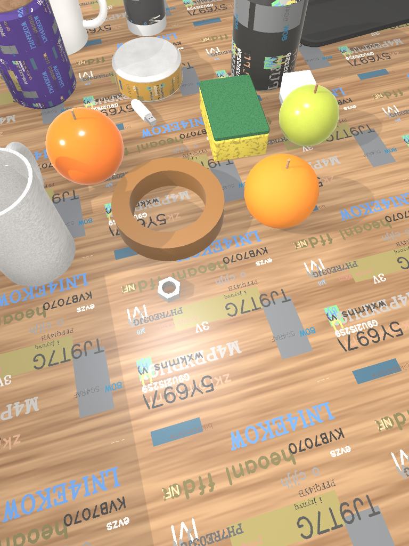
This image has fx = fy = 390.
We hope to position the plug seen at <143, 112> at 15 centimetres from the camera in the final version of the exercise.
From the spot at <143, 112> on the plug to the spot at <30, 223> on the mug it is 23 centimetres.
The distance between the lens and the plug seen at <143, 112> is 46 centimetres.
